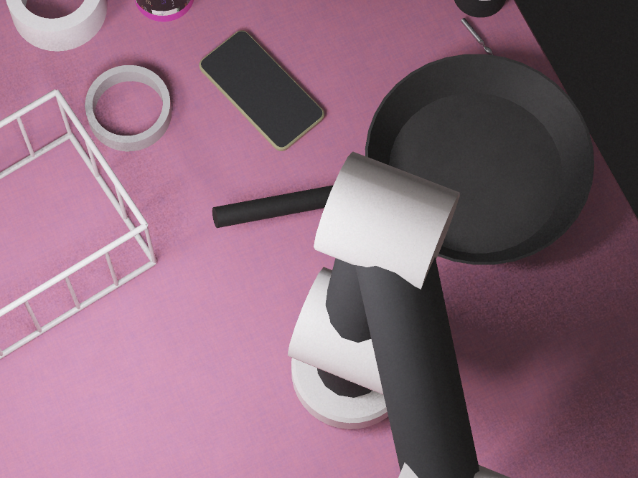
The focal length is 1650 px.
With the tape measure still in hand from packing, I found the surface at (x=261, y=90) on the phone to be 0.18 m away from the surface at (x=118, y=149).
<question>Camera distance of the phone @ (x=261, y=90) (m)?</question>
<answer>1.92 m</answer>
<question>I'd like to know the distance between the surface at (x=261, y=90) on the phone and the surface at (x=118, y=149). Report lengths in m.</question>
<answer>0.18 m</answer>
